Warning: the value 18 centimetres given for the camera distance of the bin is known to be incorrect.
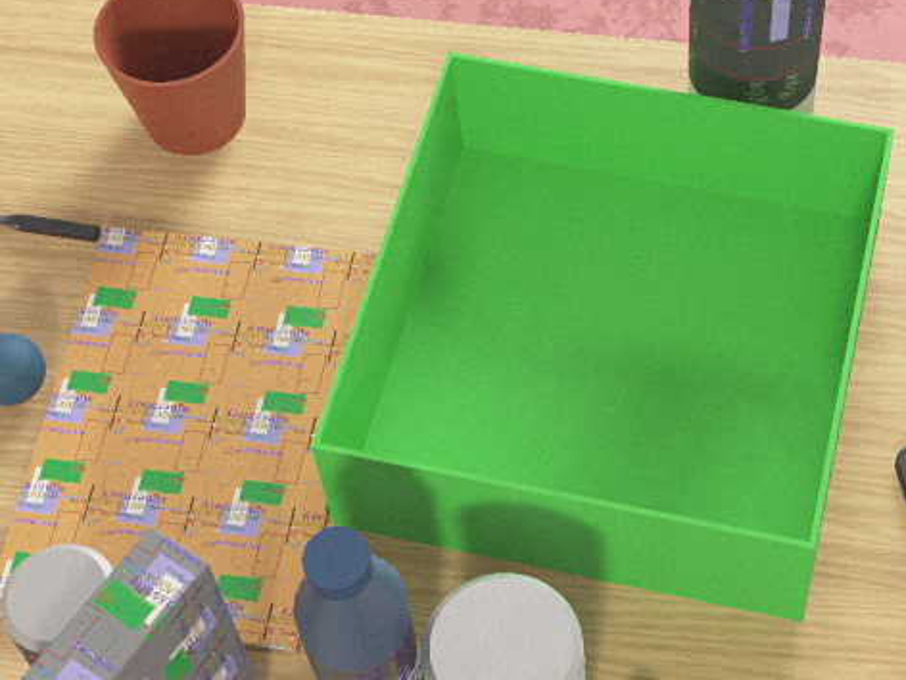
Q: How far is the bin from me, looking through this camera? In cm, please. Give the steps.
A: True size ≈ 27.0 cm
Endpoints: (367, 284), (848, 375)
Size in the image = √((848 − 367)² + (375 − 284)²) = 490 px
Focal length ≈ 2070 px
Distance = focal length × true size / size in the image = 2070 × 27.0 / 490 = 114.1 cm
